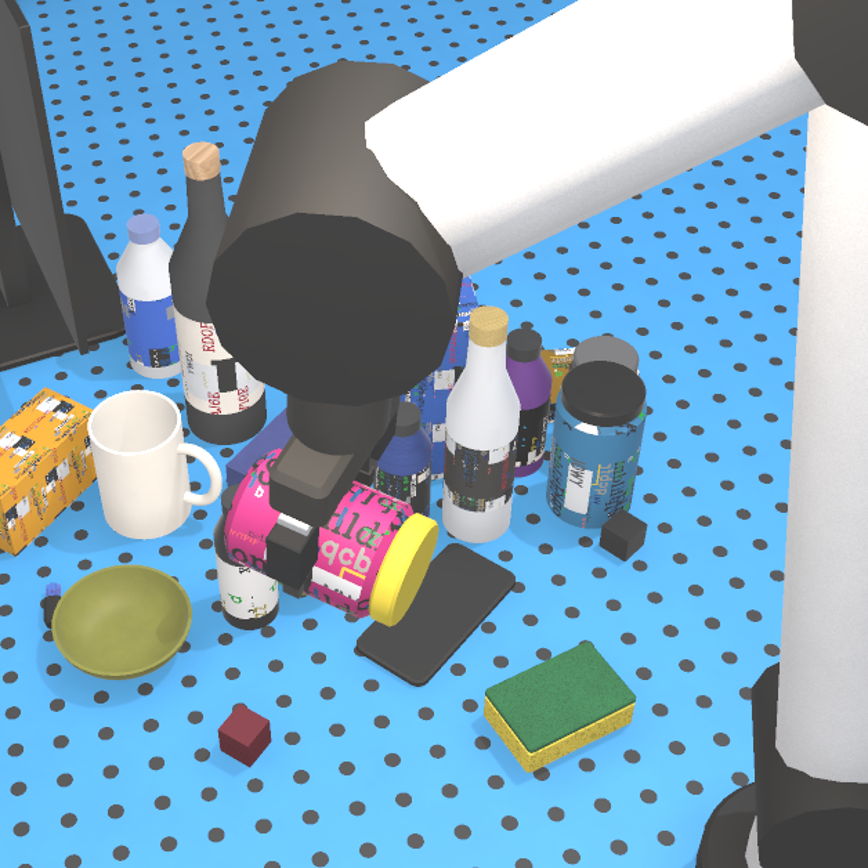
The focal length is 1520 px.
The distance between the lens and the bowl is 1.28 m.
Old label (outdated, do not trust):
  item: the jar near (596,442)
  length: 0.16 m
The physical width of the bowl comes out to 0.11 m.
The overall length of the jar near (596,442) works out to 0.15 m.
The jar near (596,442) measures 0.07 m across.
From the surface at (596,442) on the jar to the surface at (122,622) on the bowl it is 0.42 m.
